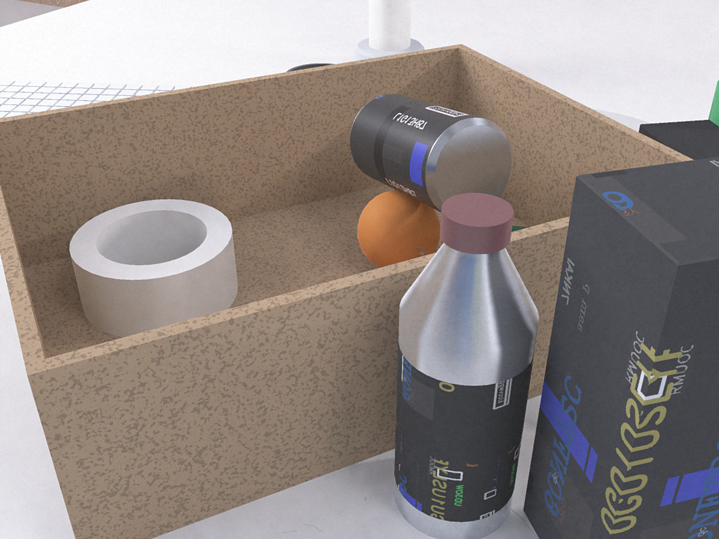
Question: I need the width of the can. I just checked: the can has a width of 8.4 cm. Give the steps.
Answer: Real span ≈ 8.4 cm (your figure)
So the width is 8.4 cm.
